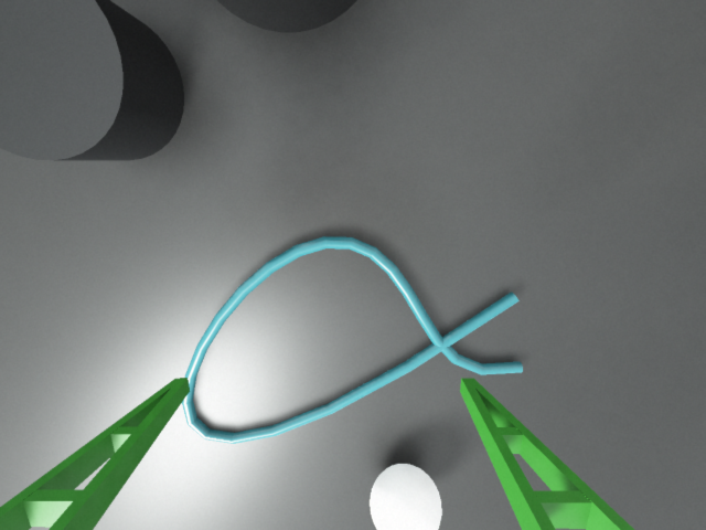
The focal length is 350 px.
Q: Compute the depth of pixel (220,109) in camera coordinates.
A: That's 0.154 metres.
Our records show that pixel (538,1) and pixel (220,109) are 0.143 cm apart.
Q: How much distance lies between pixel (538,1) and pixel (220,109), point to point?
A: About 0.143 metres, going by the photo. Is 0.143 cm a typo?
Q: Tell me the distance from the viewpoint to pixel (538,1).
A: Approximately 0.145 metres.
